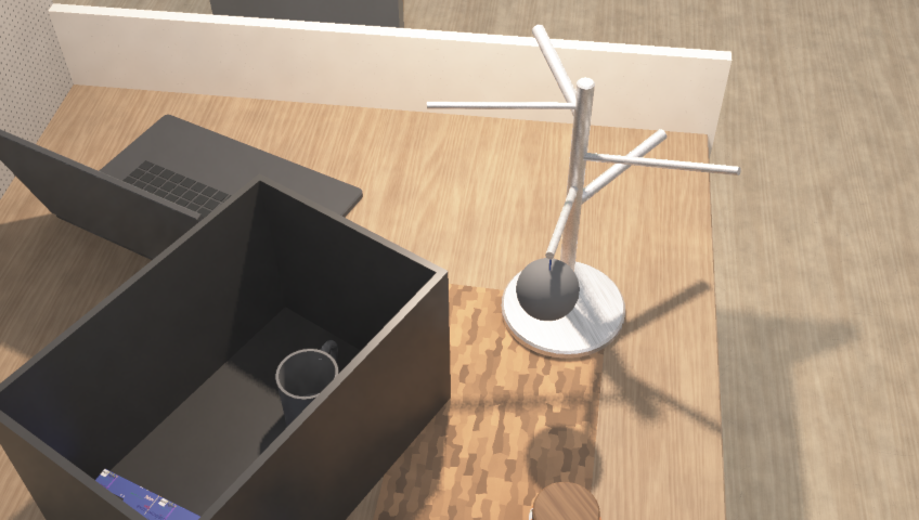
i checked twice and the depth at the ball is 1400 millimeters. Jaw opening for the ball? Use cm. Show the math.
Depth ~ 140.0 cm (from the question)
Opposite edges: (525, 267), (569, 311)
Size in pixels = sqrt((569 - 525)**2 + (311 - 267)**2) = 62 px
Focal length ~ 1030 px
Real size = depth * size in pixels / focal length = 140.0 * 62 / 1030 = 8.4 cm
